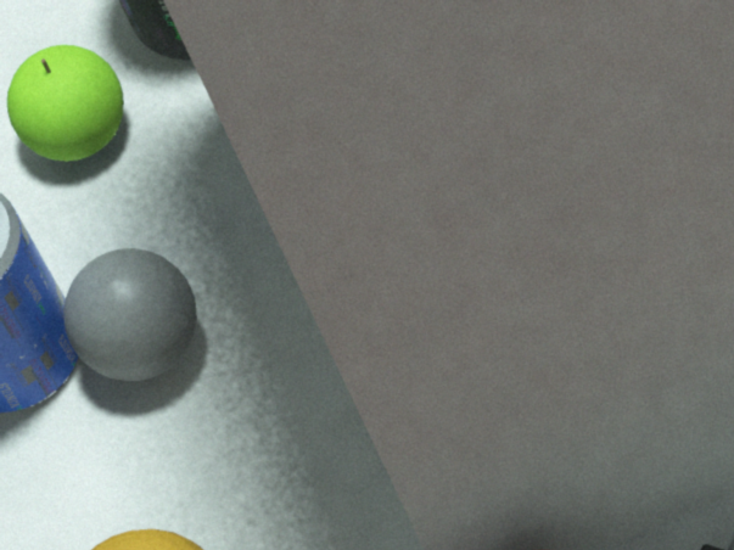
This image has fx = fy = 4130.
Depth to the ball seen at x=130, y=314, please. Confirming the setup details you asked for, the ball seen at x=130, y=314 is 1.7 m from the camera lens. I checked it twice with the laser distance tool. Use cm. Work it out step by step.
Distance from the camera ~ 170.0 cm (as stated)
There's nothing to calculate: the depth is 170.0 cm.
